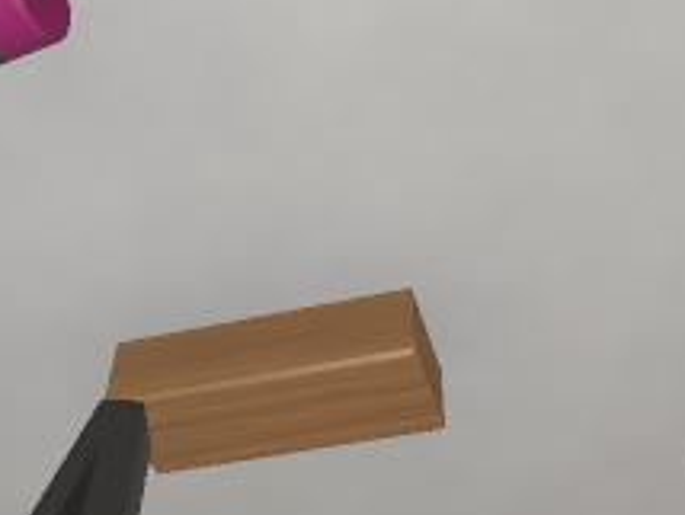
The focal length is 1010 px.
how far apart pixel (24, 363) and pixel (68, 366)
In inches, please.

Straight line: 0.4 inches.

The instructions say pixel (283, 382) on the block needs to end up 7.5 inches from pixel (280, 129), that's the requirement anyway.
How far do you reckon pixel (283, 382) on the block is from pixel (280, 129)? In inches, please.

I'd say 2.3 inches.

